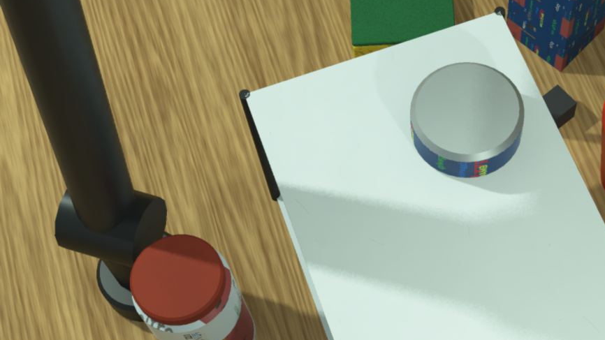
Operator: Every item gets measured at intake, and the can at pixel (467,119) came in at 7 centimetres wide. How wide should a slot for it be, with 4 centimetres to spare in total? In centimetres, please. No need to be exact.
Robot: 11 centimetres
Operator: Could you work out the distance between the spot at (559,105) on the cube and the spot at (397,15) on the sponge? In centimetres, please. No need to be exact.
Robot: 15 centimetres
